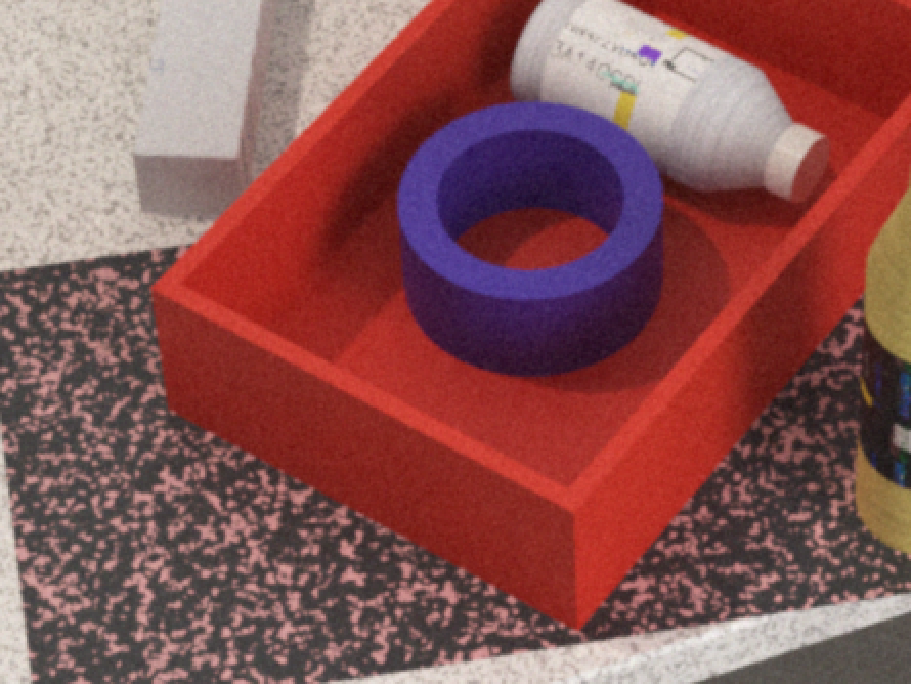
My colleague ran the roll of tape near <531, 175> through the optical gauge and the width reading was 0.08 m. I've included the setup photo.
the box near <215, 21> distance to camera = 1.43 m
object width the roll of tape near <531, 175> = 0.08 m
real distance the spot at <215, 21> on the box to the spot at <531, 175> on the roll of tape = 0.12 m
